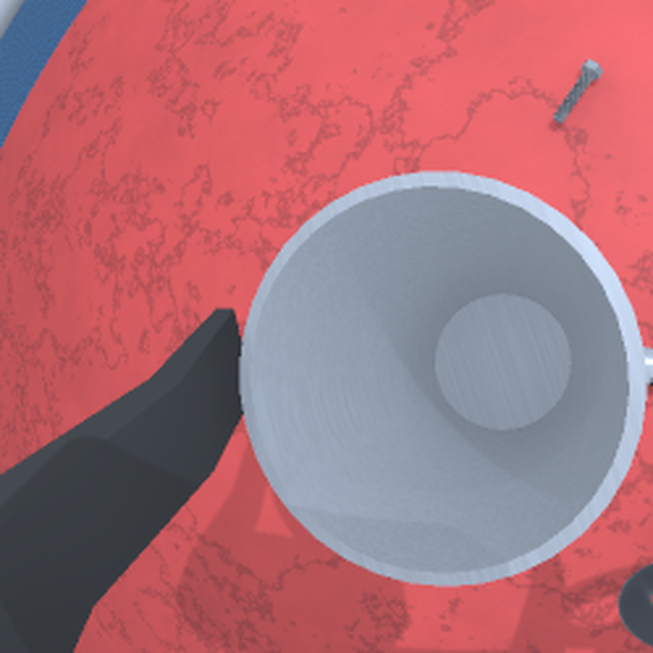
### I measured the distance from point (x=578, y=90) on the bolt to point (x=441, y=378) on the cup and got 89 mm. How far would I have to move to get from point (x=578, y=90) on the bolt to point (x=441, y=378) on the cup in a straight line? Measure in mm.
89 mm

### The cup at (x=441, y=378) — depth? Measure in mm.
128 mm

